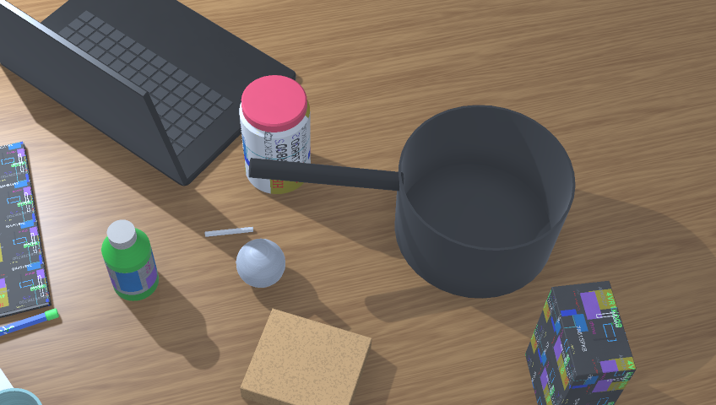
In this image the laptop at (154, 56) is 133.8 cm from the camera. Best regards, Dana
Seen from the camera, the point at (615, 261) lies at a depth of 120.5 cm.
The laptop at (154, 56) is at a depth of 133.8 cm.
